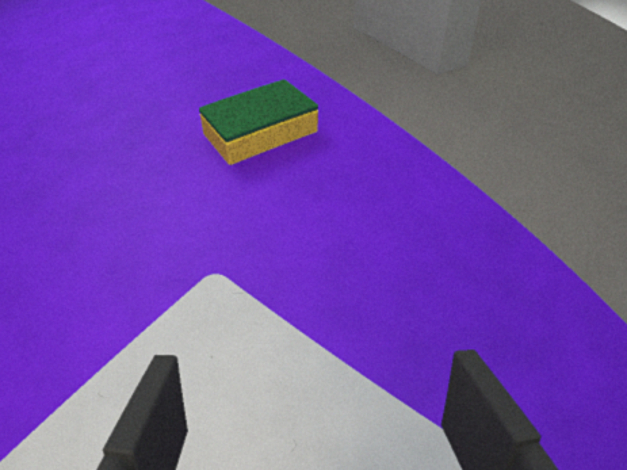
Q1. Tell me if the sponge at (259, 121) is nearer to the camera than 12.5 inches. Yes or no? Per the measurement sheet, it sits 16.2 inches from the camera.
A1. no

